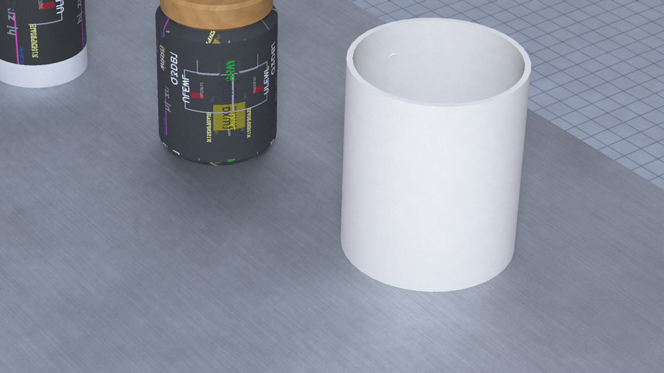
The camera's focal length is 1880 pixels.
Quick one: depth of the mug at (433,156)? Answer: 0.893 m
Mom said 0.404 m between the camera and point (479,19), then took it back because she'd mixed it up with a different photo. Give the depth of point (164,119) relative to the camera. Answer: 1.027 m
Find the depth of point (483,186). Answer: 0.909 m
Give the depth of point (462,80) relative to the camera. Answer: 0.966 m
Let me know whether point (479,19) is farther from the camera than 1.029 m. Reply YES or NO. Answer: YES
